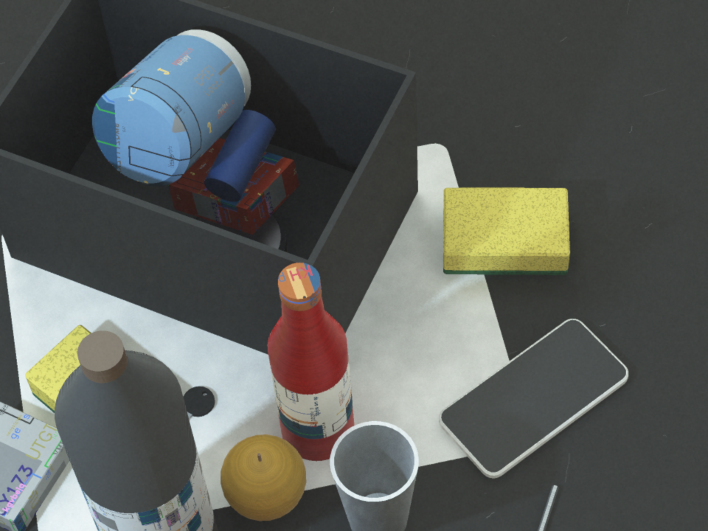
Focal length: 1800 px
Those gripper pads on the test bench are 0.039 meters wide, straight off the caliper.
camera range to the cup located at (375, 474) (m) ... 1.41
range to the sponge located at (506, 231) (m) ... 1.52
